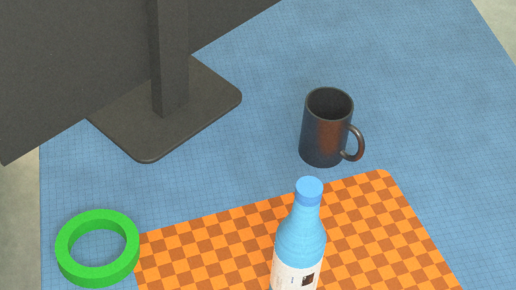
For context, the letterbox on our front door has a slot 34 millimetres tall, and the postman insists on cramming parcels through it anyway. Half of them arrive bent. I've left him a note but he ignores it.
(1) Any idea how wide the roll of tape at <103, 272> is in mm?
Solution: 105 millimetres
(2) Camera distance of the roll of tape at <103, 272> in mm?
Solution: 935 millimetres
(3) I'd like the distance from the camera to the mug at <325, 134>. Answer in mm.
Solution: 1067 millimetres
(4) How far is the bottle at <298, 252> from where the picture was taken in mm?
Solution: 837 millimetres
